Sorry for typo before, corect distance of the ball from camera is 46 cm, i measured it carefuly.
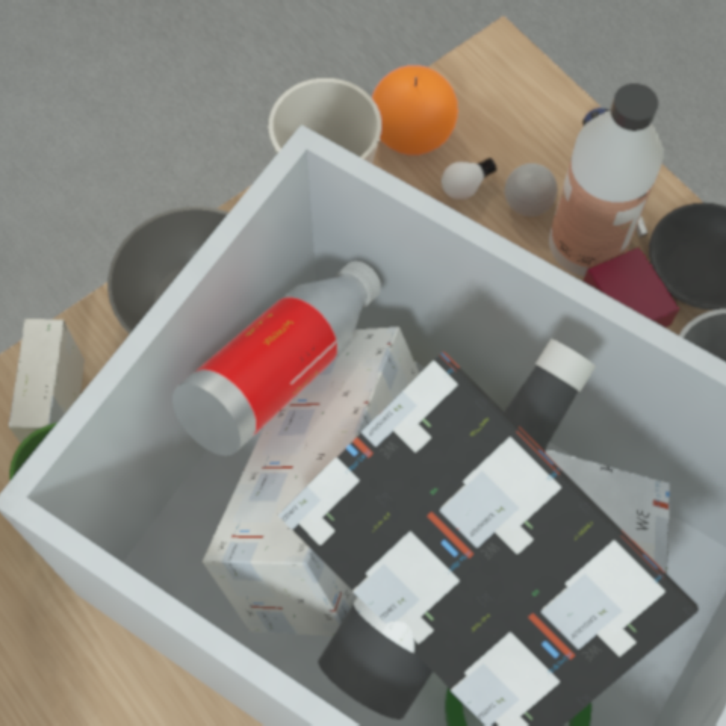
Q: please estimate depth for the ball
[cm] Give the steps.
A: Depth ≈ 46.0 cm (from the question)
There's nothing to calculate: the depth is 46.0 cm.
